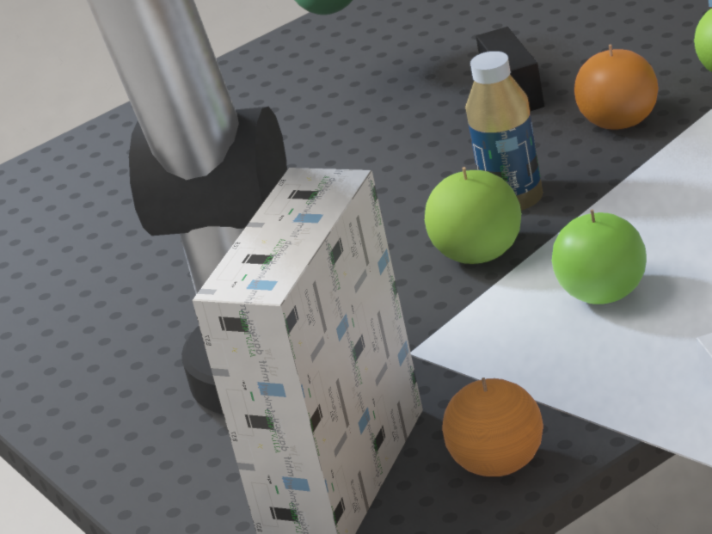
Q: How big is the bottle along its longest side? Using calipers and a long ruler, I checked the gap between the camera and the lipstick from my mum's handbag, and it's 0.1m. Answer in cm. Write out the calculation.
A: Distance from the camera ≈ 166.8 cm
Opposite edges: (487, 52), (511, 186)
Span in the image = √((511 - 487)² + (186 - 52)²) = 136 px
Focal length ≈ 2070 px
Real span = distance from the camera · span in the image / focal length = 166.8 · 136 / 2070 = 11.0 cm
